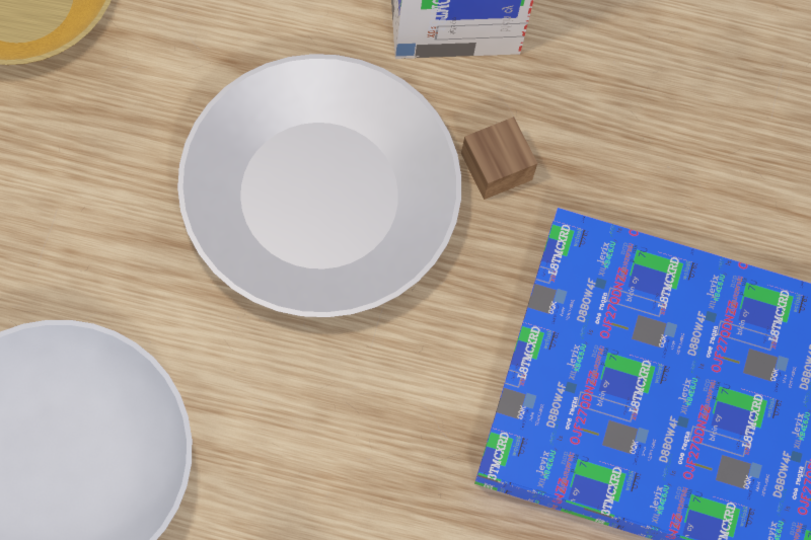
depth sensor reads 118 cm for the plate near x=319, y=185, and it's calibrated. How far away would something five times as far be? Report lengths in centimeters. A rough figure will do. 590 cm
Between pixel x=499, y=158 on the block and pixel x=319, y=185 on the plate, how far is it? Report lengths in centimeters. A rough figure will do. approx. 11 cm
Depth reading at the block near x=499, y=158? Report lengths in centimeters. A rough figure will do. approx. 116 cm
